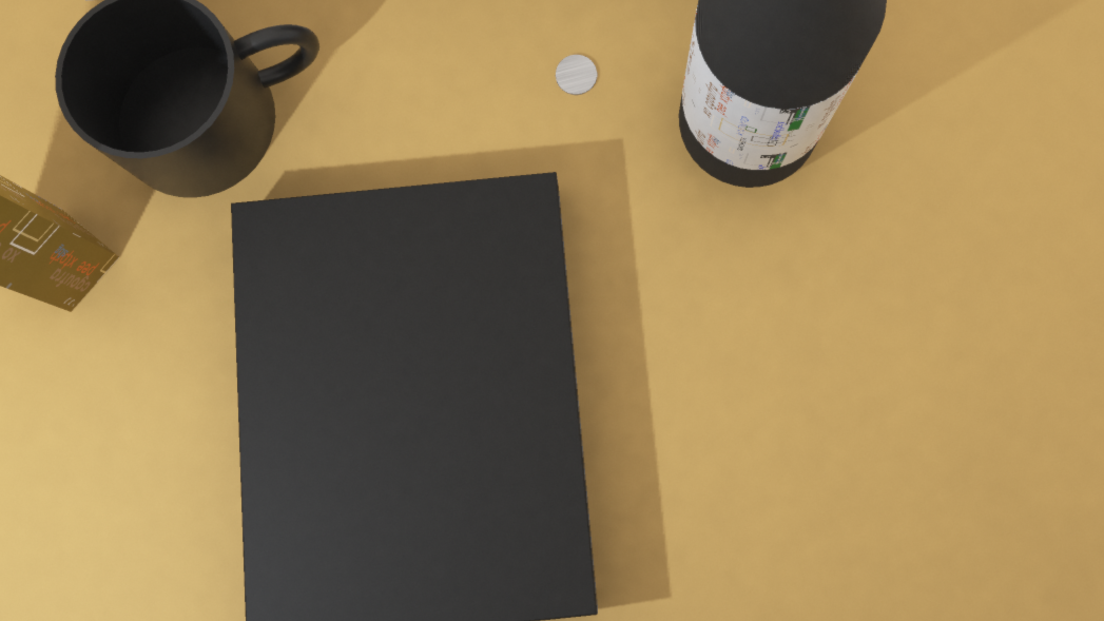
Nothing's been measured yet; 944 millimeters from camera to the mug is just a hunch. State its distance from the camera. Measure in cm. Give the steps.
Real span ≈ 11.2 cm
Edges: (74, 26), (273, 131)
Apparent span = √((273 - 74)² + (131 - 26)²) = 225 px
Focal length ≈ 1400 px
Distance from the camera = focal length × real span / apparent span = 1400 × 11.2 / 225 = 69.7 cm
